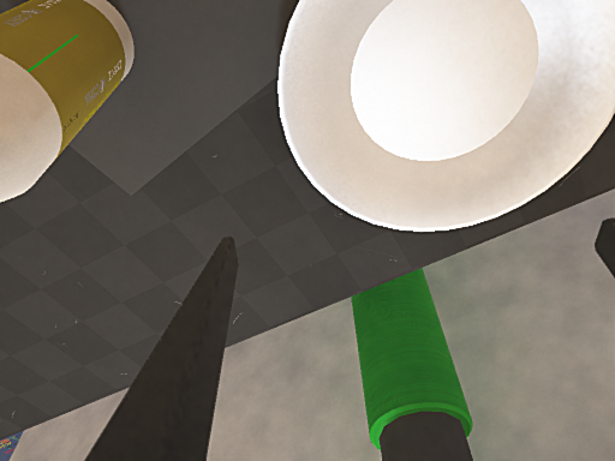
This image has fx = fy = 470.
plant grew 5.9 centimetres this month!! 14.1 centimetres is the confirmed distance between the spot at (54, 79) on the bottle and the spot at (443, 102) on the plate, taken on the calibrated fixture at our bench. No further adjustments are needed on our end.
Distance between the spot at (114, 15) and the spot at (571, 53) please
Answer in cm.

Roughly 16.9 centimetres

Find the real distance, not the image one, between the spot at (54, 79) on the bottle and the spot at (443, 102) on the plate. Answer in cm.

14.1 centimetres

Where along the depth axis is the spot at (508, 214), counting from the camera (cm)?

Roughly 23.1 centimetres

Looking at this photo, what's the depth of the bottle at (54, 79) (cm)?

Roughly 12.3 centimetres

